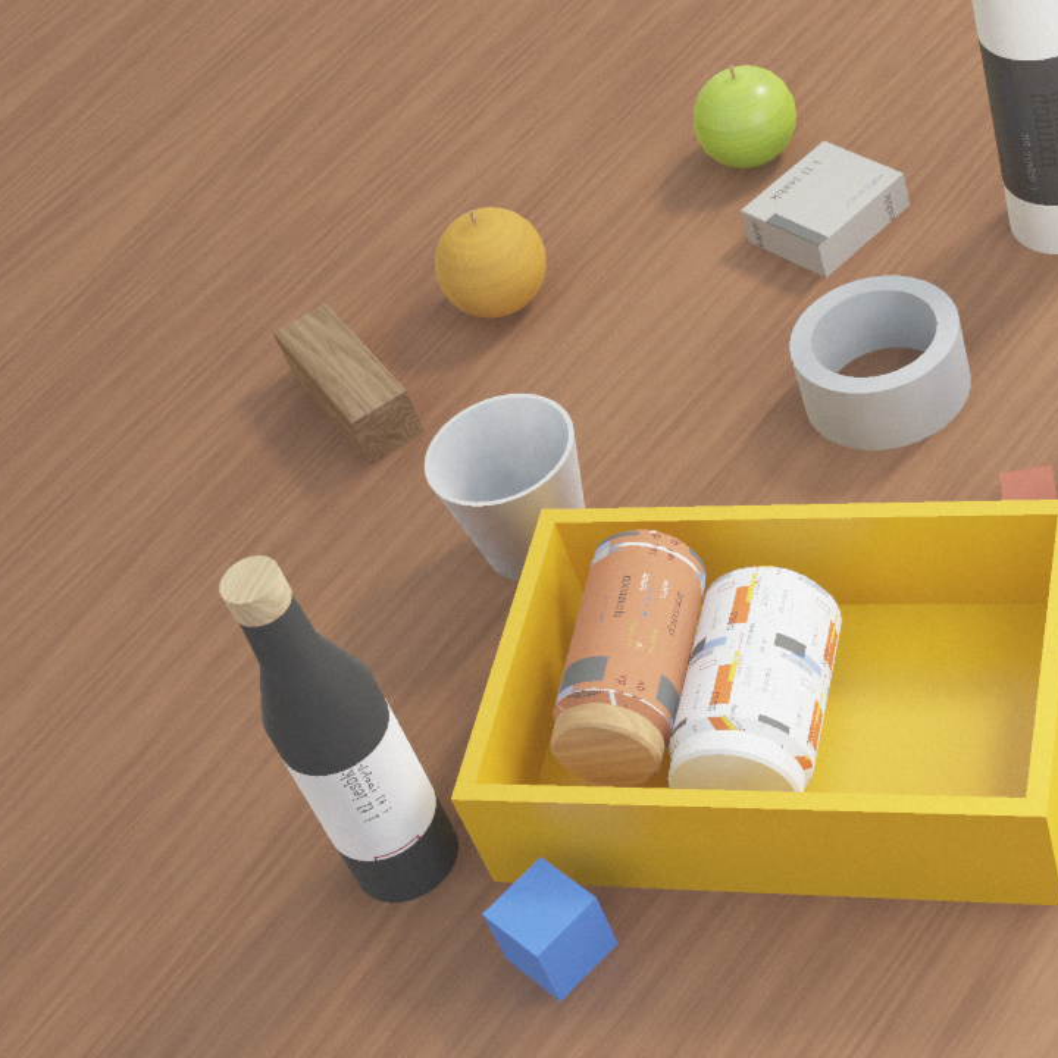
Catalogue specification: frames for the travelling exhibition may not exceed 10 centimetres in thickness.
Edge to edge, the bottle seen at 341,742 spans 5.8 centimetres.
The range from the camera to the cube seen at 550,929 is 109.4 centimetres.
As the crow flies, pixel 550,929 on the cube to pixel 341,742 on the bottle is 13.9 centimetres.
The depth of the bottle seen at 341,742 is 108.9 centimetres.
